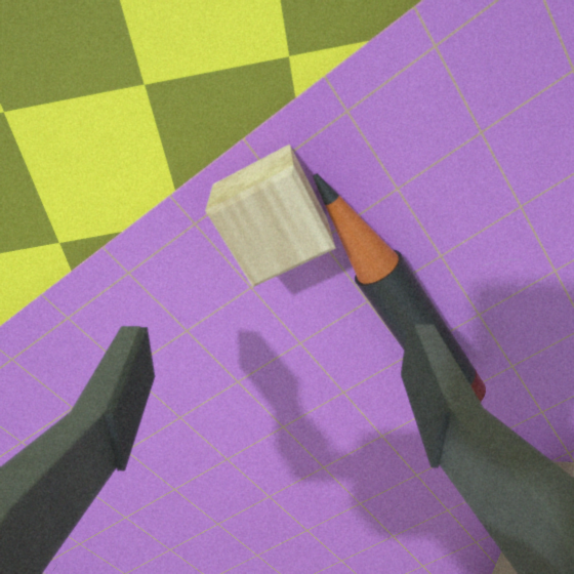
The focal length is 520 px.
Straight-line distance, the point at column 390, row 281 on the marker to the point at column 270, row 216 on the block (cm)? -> Looks like 4.3 cm.
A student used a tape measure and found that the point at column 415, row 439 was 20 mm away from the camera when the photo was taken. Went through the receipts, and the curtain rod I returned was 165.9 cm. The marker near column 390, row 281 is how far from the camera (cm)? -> Estimated at 15.1 cm.
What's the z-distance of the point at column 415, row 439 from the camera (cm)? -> About 20.3 cm, going by the photo. Is 20 mm a typo?
